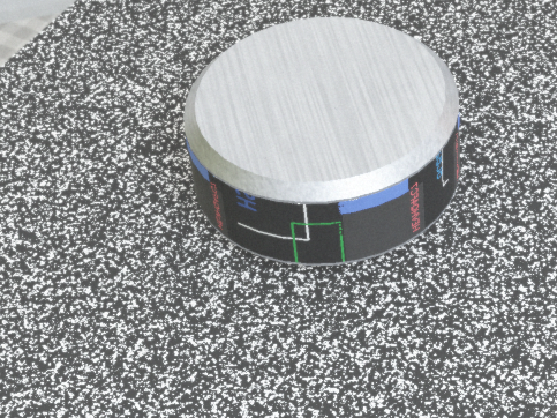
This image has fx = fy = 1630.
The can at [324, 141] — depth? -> 19.1 in.
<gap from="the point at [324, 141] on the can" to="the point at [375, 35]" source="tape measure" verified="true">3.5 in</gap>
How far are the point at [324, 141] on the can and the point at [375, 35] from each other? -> 3.5 in.
